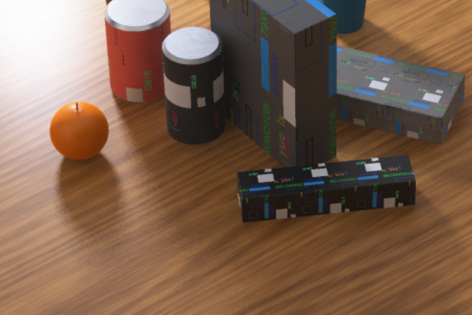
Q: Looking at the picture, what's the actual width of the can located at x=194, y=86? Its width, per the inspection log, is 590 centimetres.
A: Roughly 6 centimetres. The 590 centimetres figure must have the wrong number or unit.
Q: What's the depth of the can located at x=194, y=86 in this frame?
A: 212 centimetres
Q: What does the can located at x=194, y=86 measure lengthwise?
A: 13 centimetres
